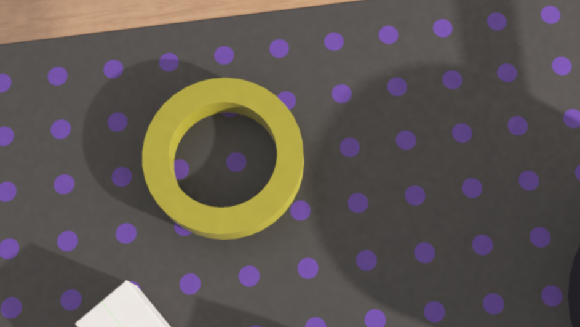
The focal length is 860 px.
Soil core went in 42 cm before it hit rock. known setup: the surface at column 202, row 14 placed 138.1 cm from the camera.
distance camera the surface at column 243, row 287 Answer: About 52.1 cm
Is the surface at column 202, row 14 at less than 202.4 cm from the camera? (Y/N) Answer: Y
